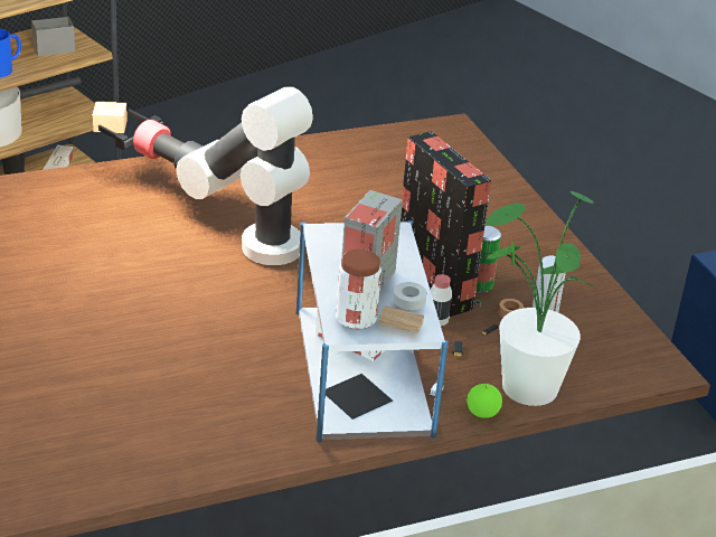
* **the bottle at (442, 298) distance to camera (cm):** 281
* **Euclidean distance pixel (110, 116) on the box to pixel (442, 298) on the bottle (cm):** 89
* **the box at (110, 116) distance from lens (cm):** 317
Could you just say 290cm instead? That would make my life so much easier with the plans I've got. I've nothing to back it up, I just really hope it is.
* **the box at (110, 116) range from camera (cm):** 317
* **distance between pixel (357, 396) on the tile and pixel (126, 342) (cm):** 46
